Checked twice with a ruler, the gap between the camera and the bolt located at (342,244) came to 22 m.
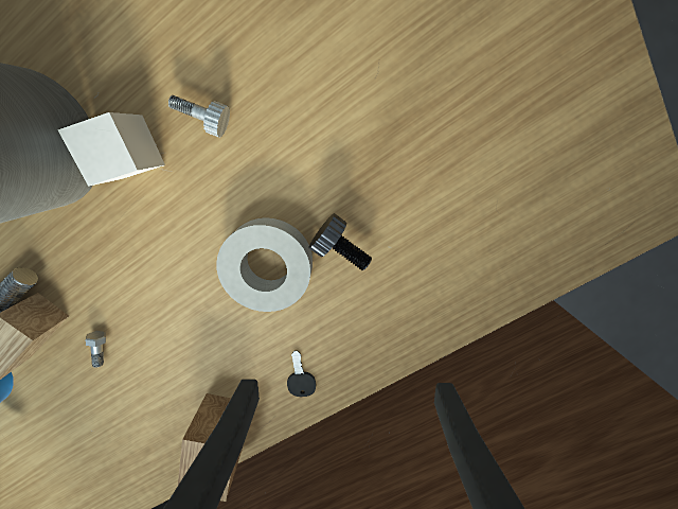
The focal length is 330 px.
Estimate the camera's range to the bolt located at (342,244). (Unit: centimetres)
Roughly 22 centimetres. The 22 m figure must have the wrong number or unit.
